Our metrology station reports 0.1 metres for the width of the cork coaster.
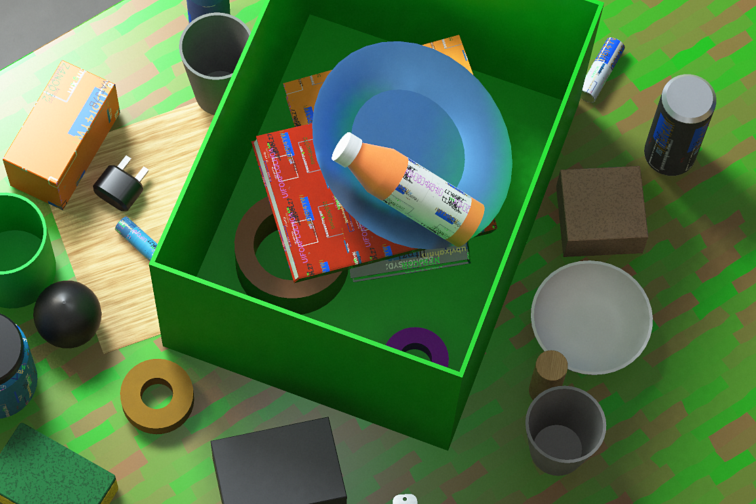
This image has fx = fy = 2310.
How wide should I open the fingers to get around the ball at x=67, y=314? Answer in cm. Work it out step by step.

Depth ≈ 224.7 cm
Edges: (35, 303), (99, 325)
Size in the image = sqrt((99 - 35)^2 + (325 - 303)^2) = 68 px
Actual size = depth * size in the image / focal length = 224.7 * 68 / 2310 = 6.6 cm
